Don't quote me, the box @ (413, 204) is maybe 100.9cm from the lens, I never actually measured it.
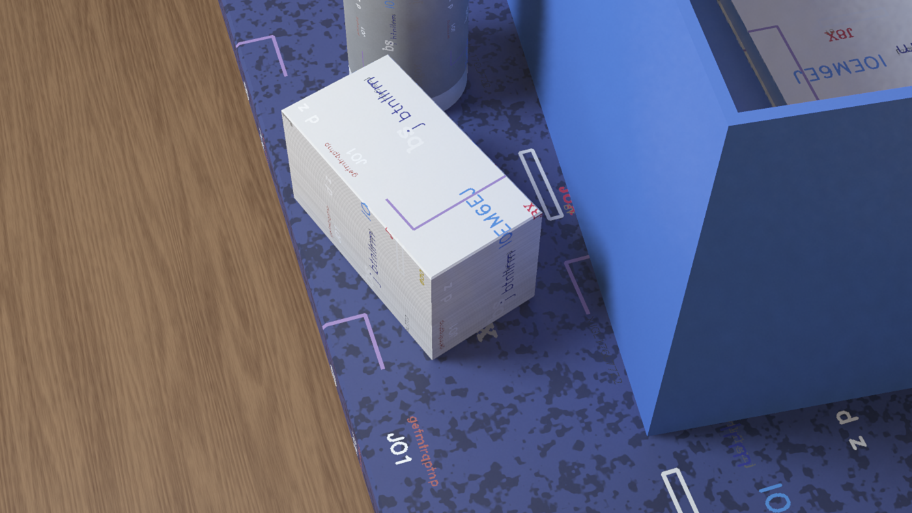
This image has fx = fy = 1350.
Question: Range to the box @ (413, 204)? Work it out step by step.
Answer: Physical span ≈ 14.1 cm
Edges: (320, 90), (508, 311)
Span in the image = √((508 − 320)² + (311 − 90)²) = 290 px
Distance = focal length × physical span / span in the image = 1350 × 14.1 / 290 = 65.6 cm
